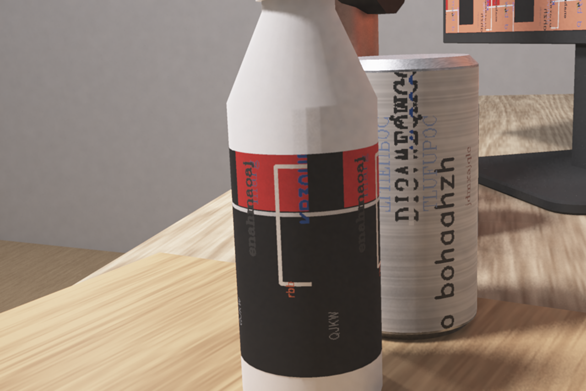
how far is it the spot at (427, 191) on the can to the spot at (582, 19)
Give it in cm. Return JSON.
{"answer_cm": 39.6}

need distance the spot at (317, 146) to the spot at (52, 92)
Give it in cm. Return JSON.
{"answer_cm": 369.7}

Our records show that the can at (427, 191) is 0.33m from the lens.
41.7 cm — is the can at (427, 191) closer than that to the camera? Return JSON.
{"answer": true}

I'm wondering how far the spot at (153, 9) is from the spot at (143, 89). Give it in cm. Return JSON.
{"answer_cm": 35.8}

